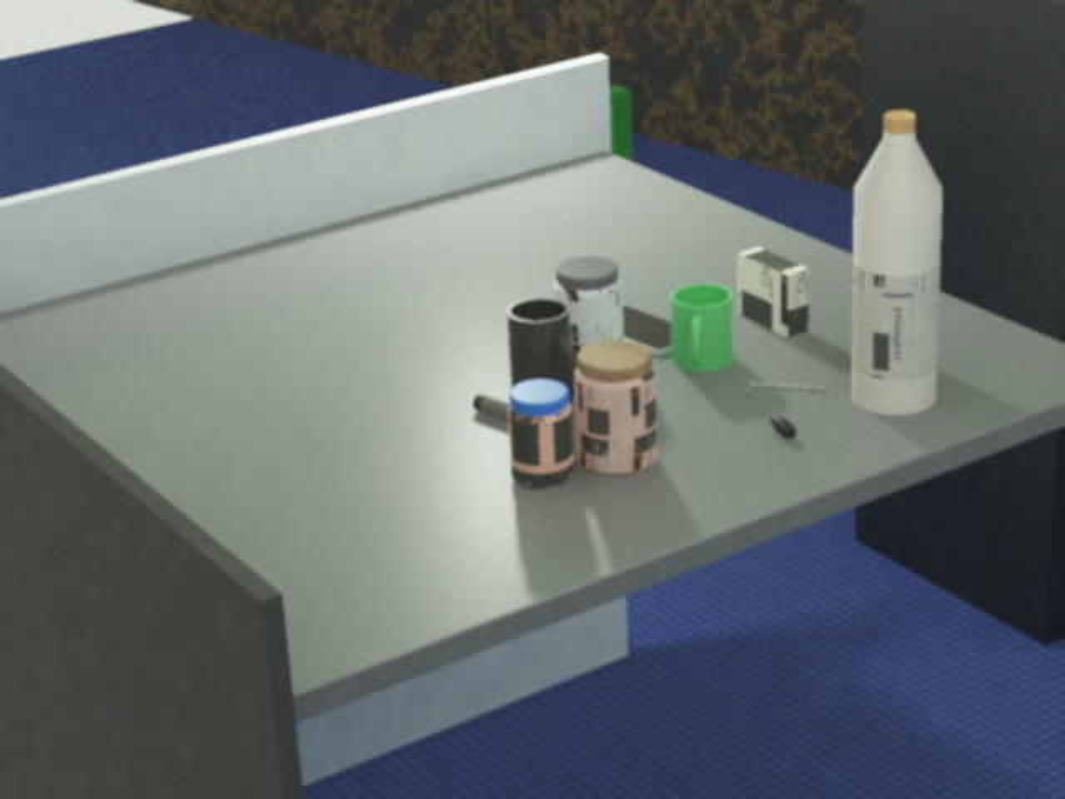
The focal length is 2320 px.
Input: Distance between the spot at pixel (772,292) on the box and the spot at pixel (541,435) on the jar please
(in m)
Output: 0.46 metres
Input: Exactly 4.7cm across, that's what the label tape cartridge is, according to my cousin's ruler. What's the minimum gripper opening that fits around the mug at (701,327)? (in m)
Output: 0.06 metres
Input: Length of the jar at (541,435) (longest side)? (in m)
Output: 0.11 metres
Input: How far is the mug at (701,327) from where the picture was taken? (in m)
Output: 2.49 metres
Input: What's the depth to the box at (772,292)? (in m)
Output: 2.6 metres
